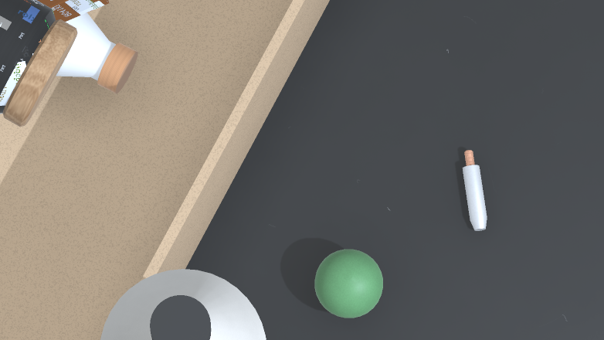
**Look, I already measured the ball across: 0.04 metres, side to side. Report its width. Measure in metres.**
0.04 metres.

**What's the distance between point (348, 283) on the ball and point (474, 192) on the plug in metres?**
0.1 metres.

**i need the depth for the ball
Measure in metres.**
1.33 metres.

